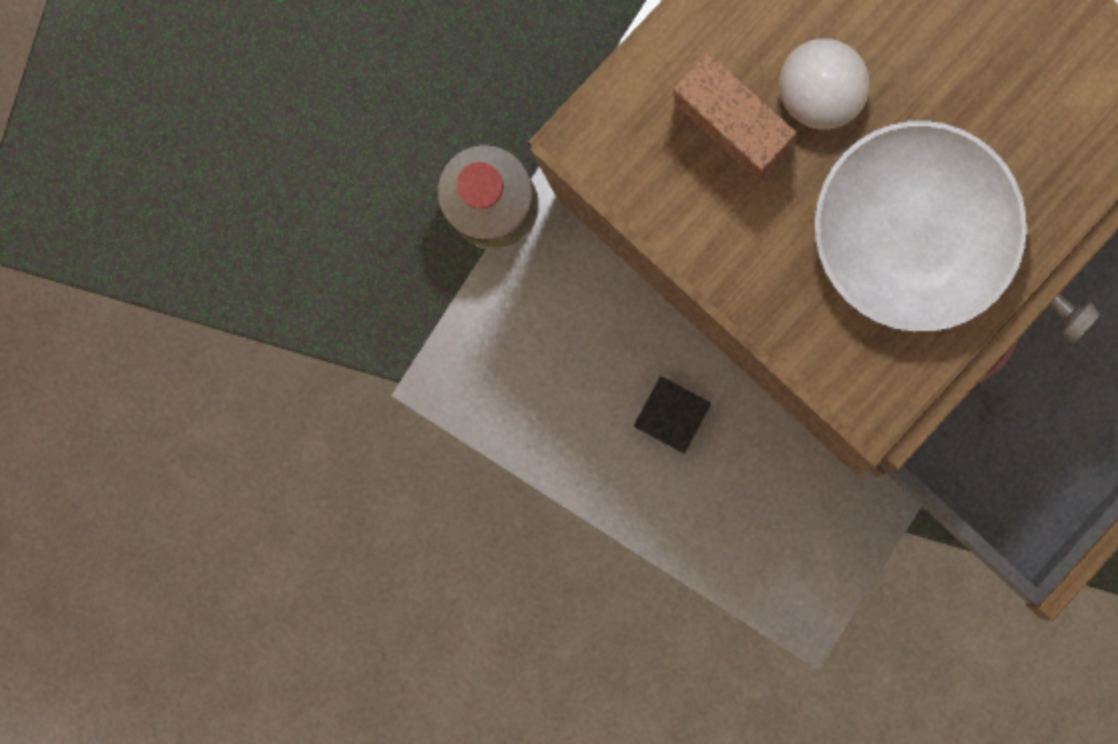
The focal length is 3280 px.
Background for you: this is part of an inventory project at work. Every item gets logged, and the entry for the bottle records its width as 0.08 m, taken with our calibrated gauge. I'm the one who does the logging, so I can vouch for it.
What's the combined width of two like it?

0.16 m

